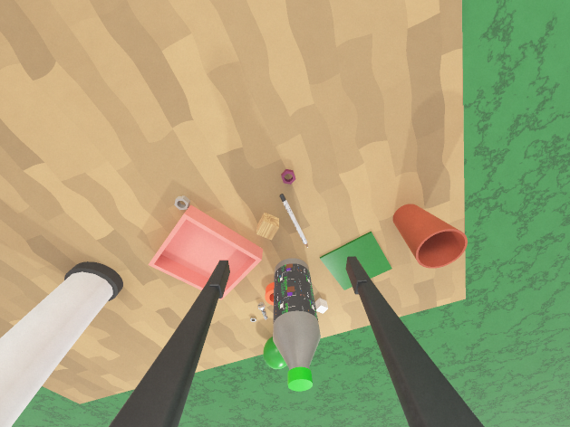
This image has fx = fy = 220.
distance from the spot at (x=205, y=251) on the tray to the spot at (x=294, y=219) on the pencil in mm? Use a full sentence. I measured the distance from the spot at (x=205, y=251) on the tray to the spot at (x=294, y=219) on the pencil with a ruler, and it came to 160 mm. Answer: The direct distance between the spot at (x=205, y=251) on the tray and the spot at (x=294, y=219) on the pencil works out to 160 mm.
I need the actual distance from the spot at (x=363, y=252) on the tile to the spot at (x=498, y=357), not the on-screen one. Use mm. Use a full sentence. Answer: Taking depth into account, the spot at (x=363, y=252) on the tile and the spot at (x=498, y=357) are 2246 mm apart.
